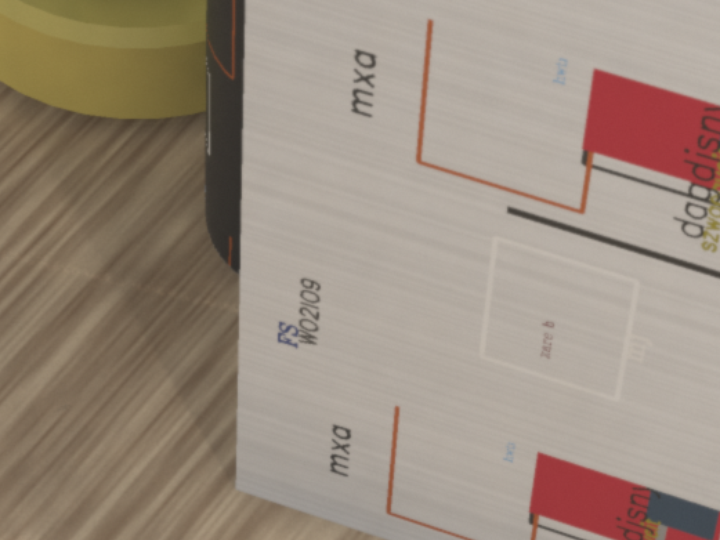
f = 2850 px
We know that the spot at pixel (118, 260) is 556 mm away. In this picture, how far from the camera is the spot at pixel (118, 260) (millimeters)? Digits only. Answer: 556
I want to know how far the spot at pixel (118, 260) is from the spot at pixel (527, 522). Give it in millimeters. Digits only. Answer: 108
